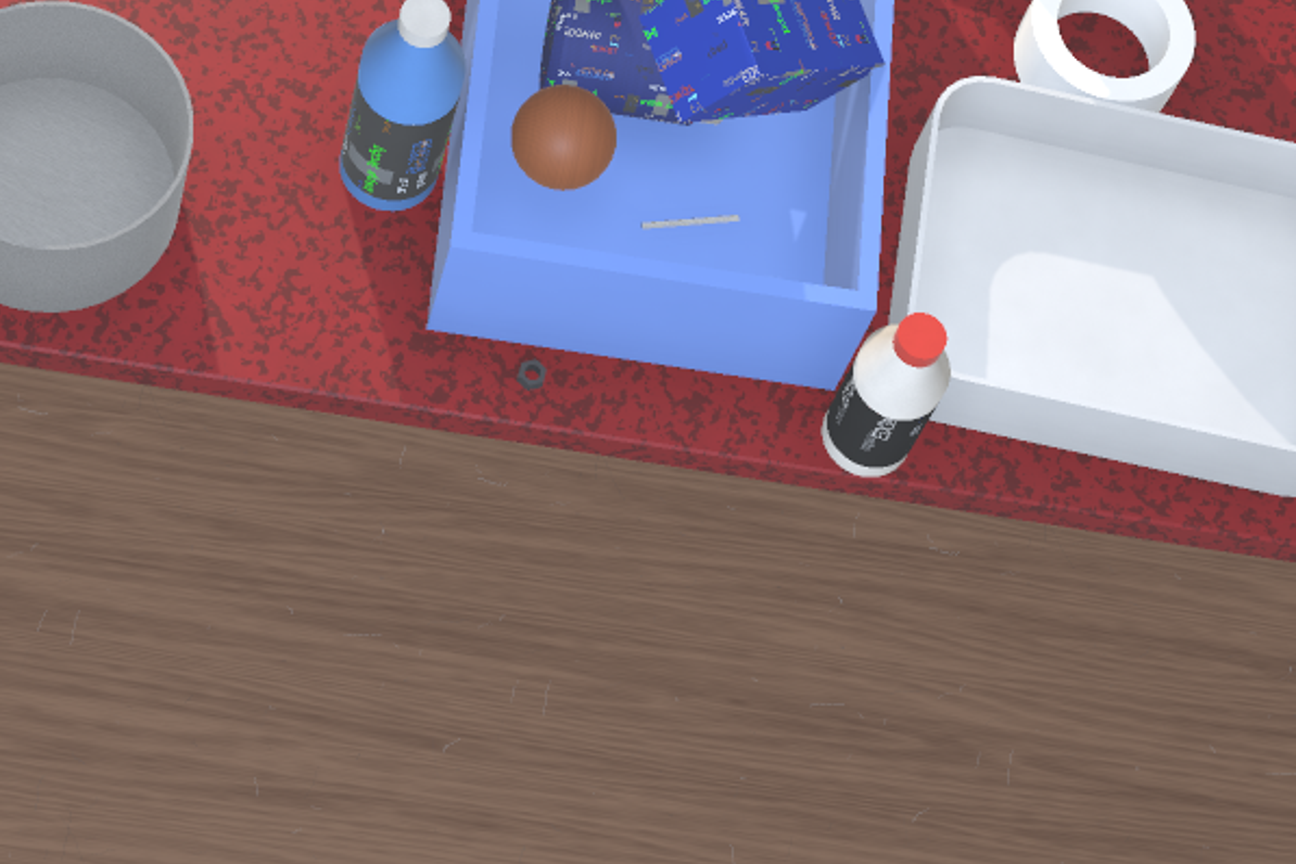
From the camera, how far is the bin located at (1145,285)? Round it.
Close to 2.4 metres.

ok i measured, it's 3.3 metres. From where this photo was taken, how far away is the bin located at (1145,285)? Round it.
3.3 metres.

